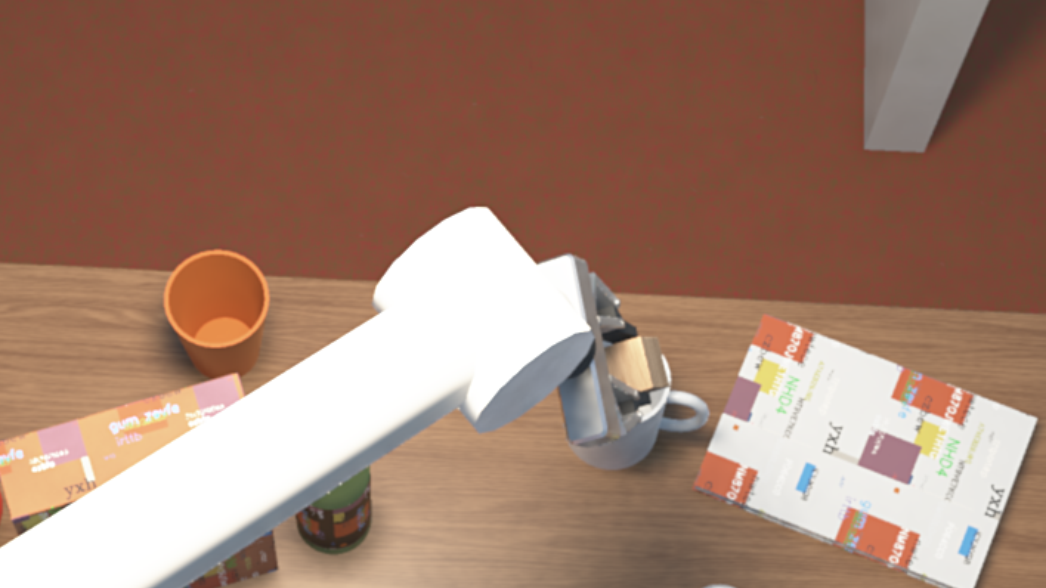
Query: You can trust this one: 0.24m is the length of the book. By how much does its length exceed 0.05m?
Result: 0.19m
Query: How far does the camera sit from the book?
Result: 2.18m
